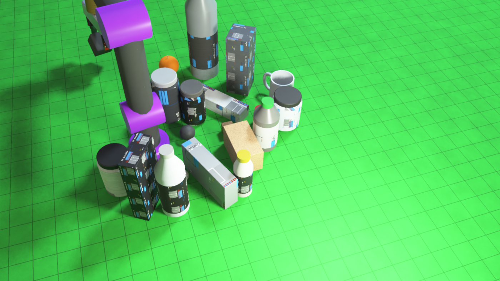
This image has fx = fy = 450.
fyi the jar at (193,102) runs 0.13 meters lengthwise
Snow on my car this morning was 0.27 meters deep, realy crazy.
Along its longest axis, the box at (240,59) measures 0.207 meters.
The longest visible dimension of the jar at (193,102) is 0.13 meters.
